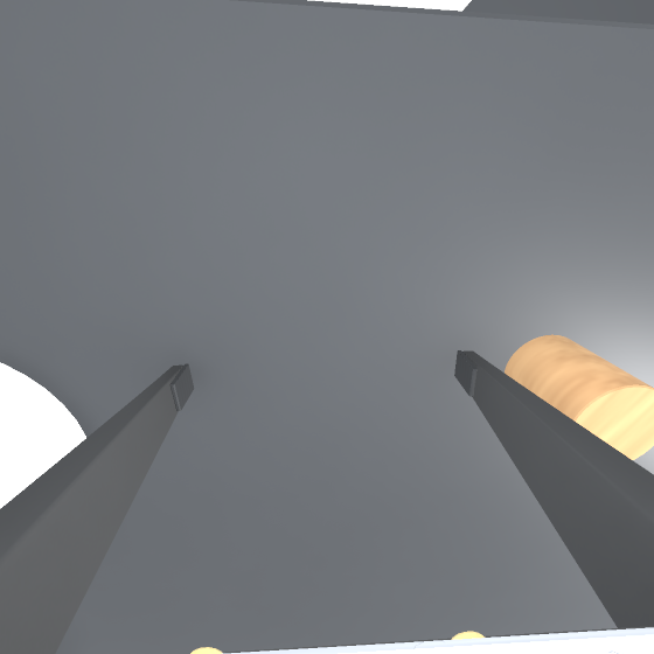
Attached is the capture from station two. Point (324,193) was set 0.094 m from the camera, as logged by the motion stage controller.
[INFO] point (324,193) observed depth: 0.094 m
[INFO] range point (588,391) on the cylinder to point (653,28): 0.091 m
